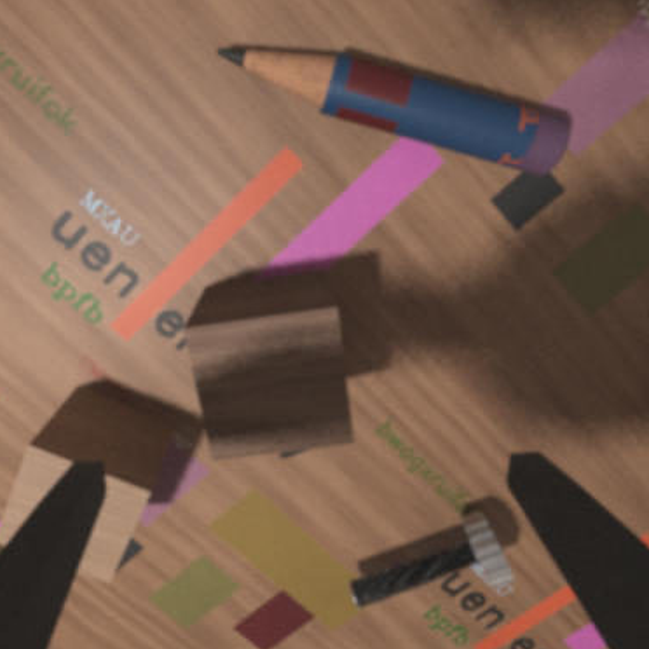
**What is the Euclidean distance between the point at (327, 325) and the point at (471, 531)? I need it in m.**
0.102

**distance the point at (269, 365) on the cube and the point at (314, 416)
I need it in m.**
0.019

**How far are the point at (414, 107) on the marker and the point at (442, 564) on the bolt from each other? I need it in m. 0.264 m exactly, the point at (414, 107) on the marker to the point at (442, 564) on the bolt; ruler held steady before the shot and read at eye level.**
0.264

